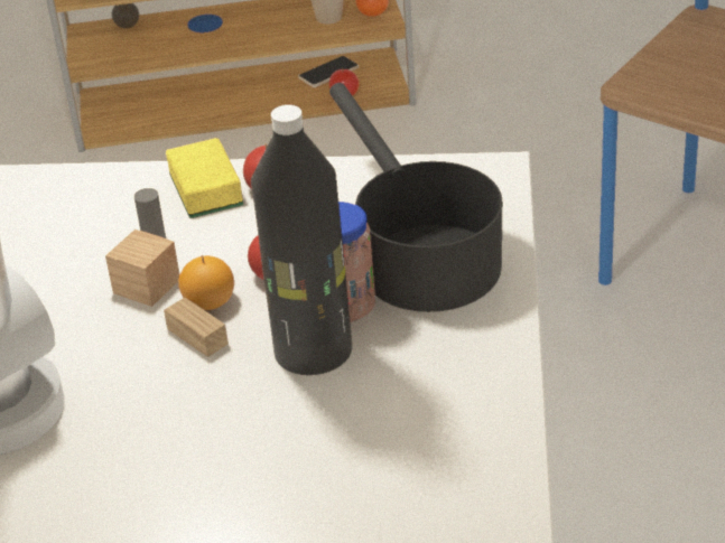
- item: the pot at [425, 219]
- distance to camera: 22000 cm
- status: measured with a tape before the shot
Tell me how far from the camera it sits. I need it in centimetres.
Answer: It looks closer to 190 cm, so I'd double-check that 22000 cm.
